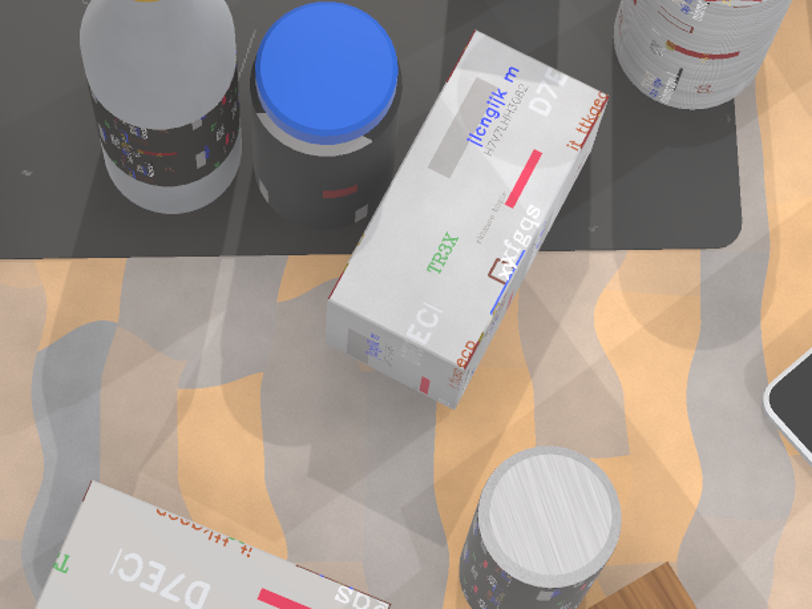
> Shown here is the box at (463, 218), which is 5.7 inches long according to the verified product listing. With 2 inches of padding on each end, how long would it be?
9.7 inches
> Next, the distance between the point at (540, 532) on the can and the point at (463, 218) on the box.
5.9 inches
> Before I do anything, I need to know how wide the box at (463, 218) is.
2.6 inches
